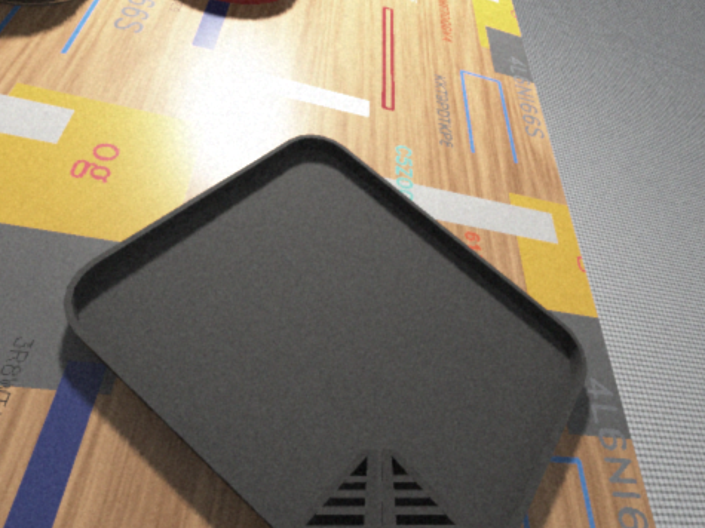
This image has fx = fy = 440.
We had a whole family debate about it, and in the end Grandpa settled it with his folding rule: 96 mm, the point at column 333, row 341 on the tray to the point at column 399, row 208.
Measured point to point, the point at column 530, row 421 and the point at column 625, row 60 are 2318 mm apart.
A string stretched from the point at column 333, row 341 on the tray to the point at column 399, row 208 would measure 96 mm.
